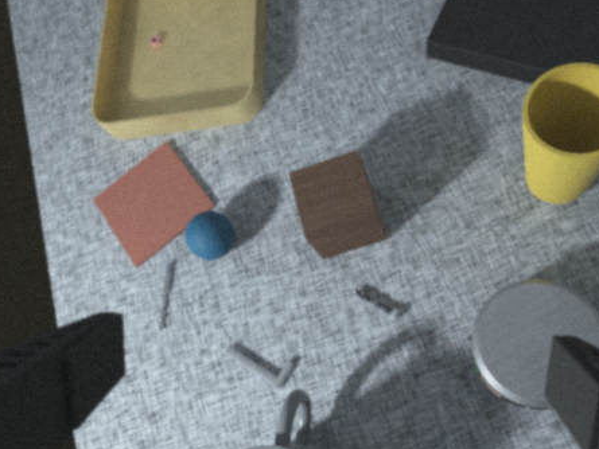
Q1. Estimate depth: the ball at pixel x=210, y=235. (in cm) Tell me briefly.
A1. Close to 44.6 cm.

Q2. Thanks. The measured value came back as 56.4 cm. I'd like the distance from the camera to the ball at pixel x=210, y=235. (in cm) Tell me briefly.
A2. 56.4 cm.

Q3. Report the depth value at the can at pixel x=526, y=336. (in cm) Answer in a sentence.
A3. The depth is 44.7 cm.

